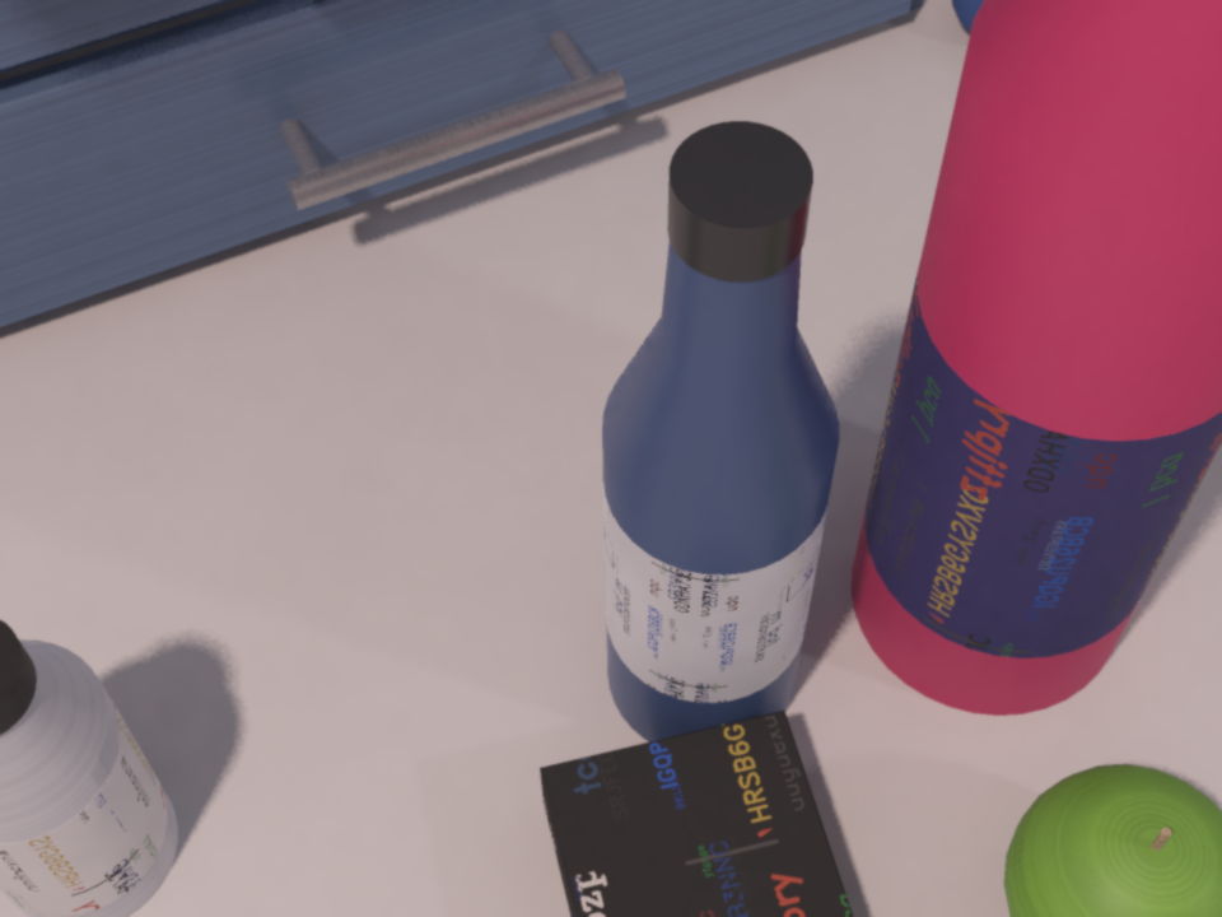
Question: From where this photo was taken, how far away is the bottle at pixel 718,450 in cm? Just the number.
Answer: 40.2

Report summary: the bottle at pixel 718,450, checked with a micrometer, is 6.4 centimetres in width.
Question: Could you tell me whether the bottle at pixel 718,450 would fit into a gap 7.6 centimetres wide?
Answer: Yep.

